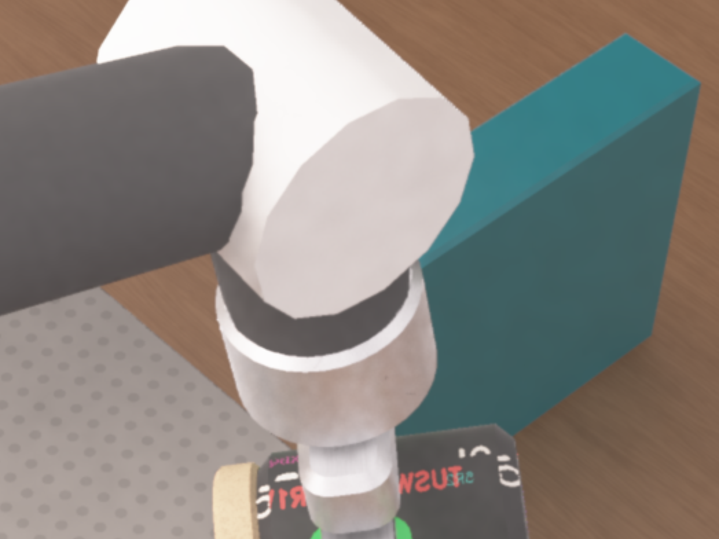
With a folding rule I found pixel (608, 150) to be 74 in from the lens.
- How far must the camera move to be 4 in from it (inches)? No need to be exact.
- 70 in
